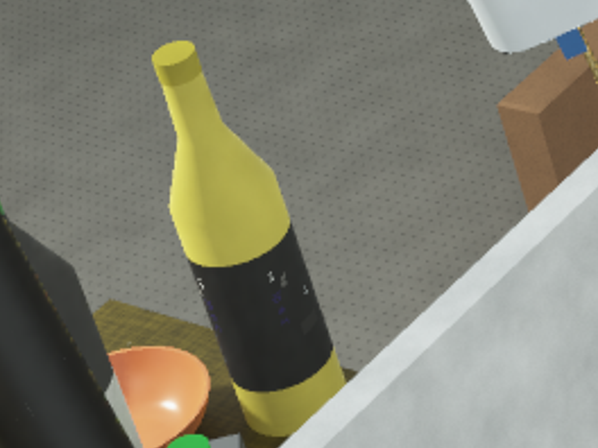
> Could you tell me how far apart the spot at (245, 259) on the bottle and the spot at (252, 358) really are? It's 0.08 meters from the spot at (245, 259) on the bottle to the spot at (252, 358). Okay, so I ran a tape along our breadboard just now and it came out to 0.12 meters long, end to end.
0.08 meters
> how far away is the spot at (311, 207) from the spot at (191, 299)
0.19 meters
